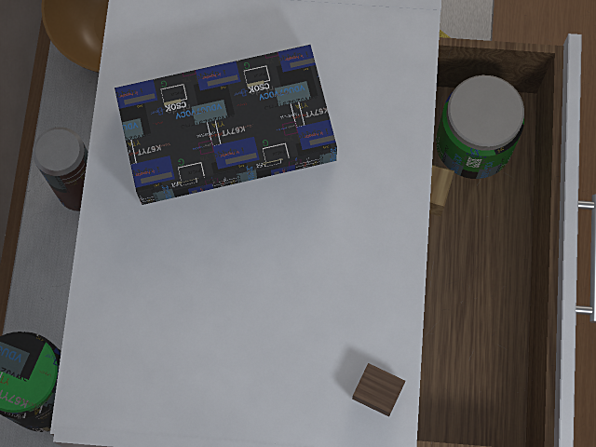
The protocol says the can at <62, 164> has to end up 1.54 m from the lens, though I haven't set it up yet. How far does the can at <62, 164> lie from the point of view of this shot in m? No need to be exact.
1.27

